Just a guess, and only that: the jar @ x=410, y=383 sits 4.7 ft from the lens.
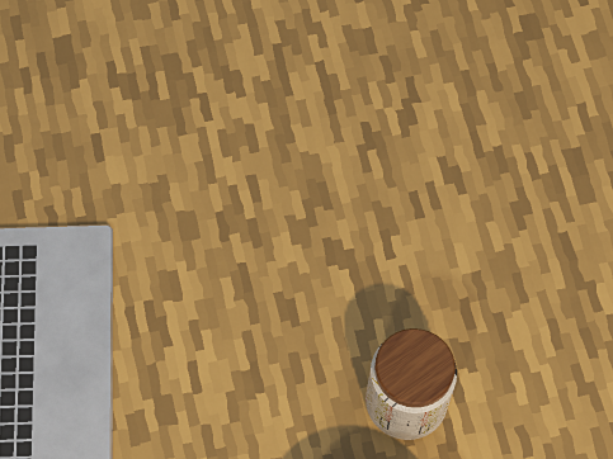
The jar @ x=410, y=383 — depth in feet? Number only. 5.6
